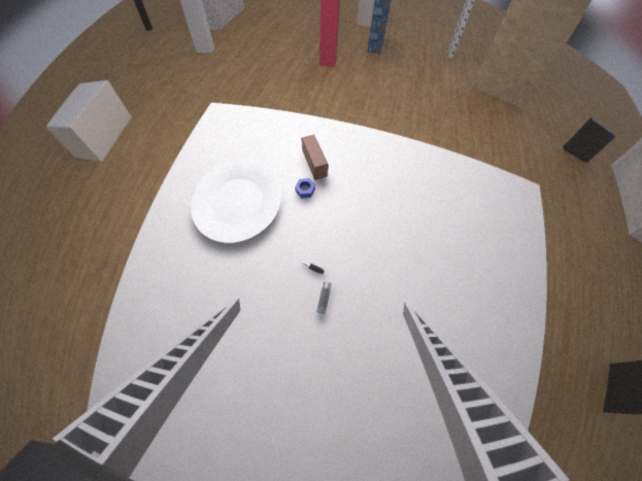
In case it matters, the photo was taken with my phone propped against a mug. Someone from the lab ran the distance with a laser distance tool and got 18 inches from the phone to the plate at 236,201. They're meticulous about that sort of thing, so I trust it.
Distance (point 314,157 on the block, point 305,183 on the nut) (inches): 1.9
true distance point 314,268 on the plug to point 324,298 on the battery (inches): 1.8
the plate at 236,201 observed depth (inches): 18
